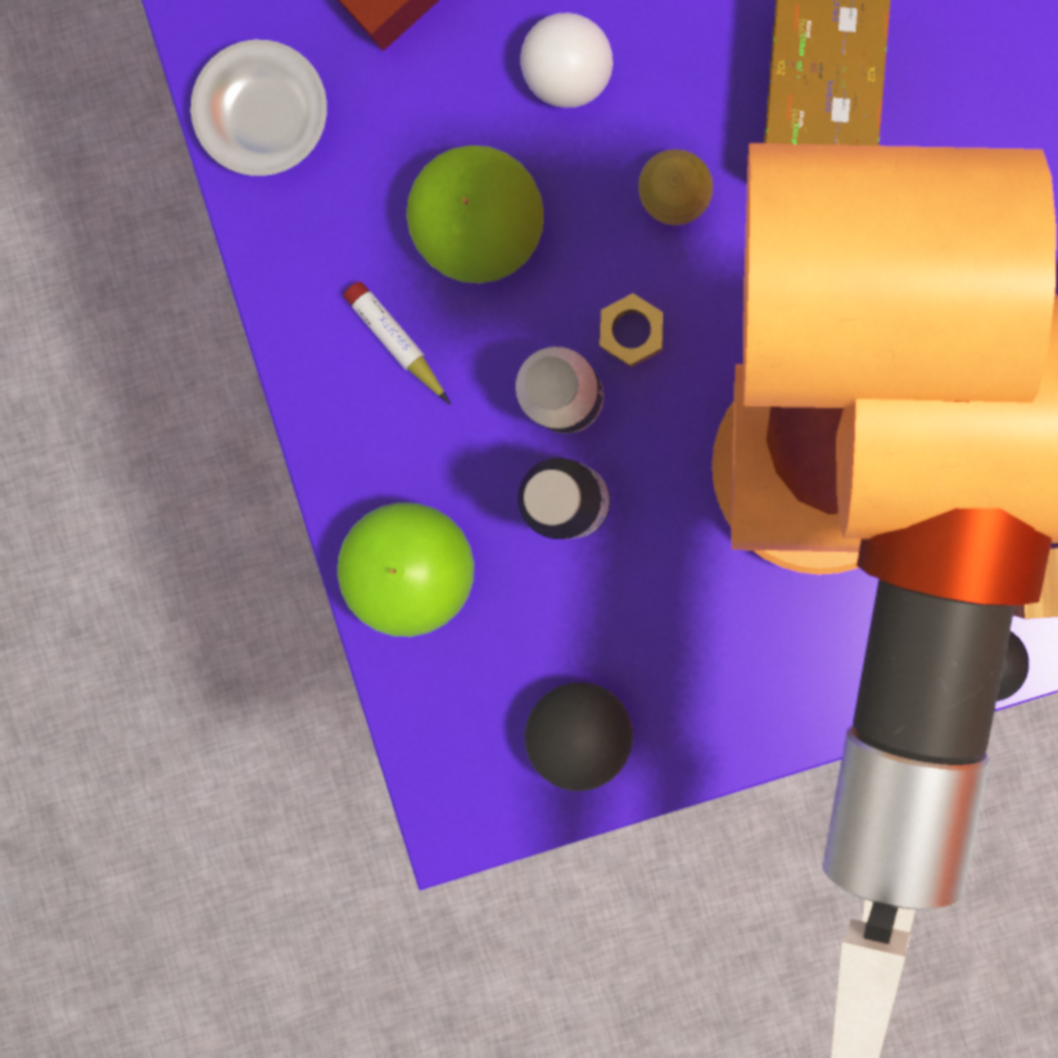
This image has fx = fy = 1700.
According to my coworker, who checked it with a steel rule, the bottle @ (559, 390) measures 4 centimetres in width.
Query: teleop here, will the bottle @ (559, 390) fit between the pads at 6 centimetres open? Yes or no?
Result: yes
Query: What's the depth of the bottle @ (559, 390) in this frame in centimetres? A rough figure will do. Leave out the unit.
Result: 86
